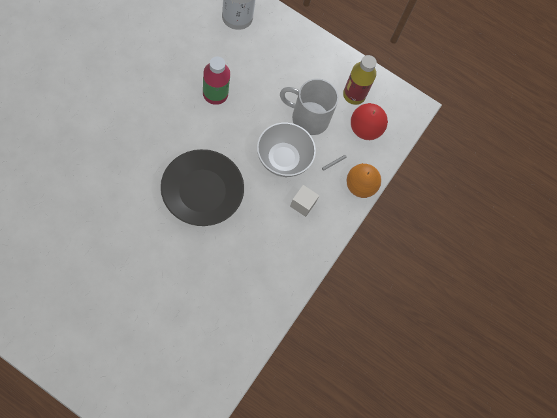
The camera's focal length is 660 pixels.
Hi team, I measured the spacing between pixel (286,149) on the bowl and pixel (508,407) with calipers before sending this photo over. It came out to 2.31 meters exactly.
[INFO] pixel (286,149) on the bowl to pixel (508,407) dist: 2.31 meters
